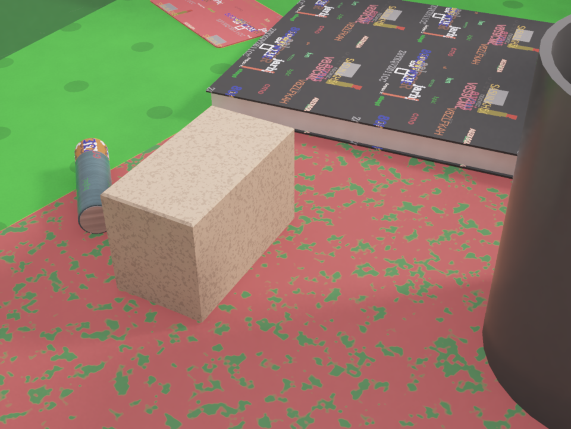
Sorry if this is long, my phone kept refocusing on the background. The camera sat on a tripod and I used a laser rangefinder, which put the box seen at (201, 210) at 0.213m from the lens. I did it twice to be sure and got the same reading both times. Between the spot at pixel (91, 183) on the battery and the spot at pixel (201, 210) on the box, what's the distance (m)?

About 0.069m.

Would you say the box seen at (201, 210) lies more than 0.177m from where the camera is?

Yep.

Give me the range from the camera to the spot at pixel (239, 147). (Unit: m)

About 0.238m.

